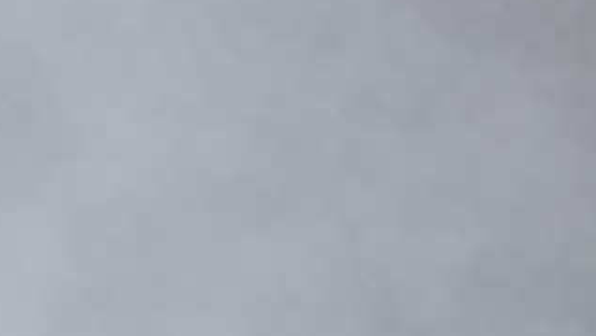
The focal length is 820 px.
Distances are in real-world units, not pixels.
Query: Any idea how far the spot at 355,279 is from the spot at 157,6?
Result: 11.8 cm
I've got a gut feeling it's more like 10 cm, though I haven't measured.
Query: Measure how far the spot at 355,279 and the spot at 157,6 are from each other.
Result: 11.8 cm
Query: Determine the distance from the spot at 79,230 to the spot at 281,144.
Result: 7.8 cm
